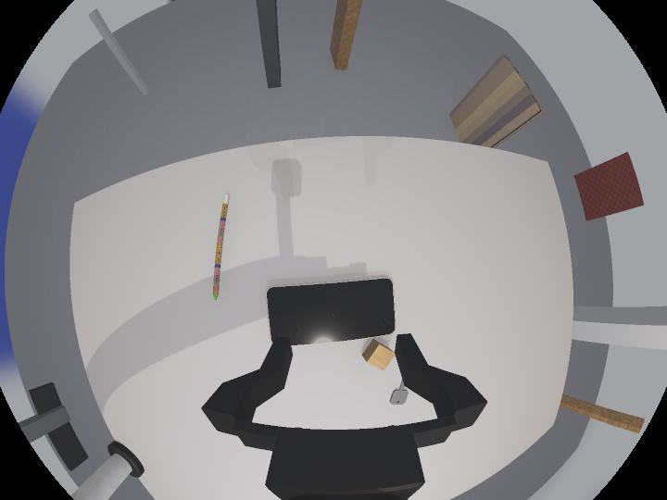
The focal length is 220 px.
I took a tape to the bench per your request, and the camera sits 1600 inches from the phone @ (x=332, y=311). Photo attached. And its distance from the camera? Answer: It looks closer to 9.7 inches, so I'd double-check that 1600 inches.
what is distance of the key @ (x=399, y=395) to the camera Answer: 9.7 inches or so.
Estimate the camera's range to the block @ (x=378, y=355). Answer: Close to 9.1 inches.
